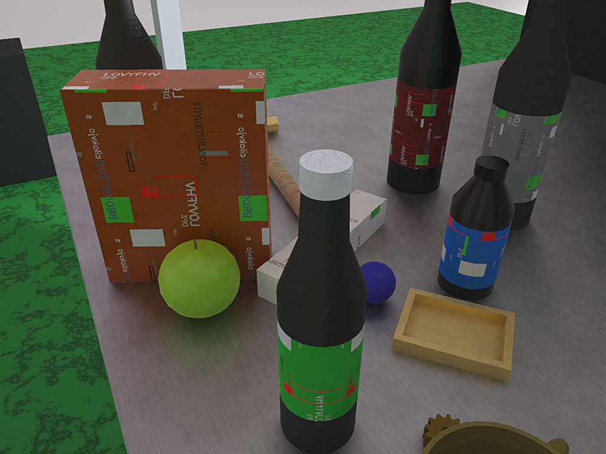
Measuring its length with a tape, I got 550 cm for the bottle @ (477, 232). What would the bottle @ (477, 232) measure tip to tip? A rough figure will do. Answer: Roughly 15 cm. The 550 cm figure must have the wrong number or unit.
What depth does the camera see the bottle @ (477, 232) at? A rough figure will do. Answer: Approximately 49 cm.
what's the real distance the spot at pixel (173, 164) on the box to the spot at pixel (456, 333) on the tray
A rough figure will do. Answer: Approximately 31 cm.
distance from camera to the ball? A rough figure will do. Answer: Approximately 51 cm.
